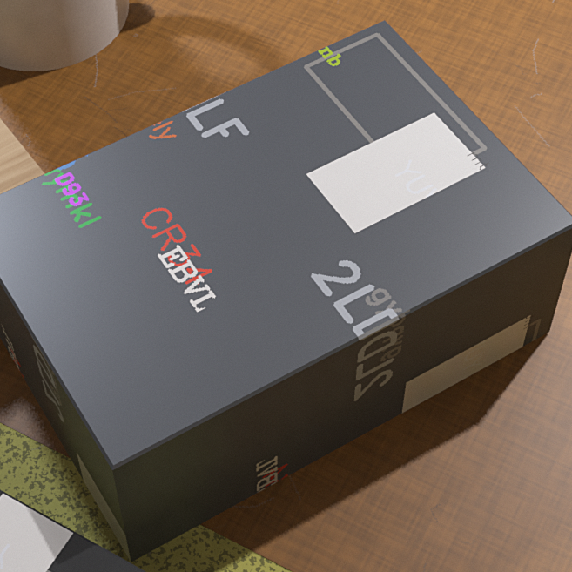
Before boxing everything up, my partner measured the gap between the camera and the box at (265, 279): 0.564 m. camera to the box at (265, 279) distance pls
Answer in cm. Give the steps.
Distance ~ 56.4 cm, as given
There's nothing to calculate: the depth is 56.4 cm.
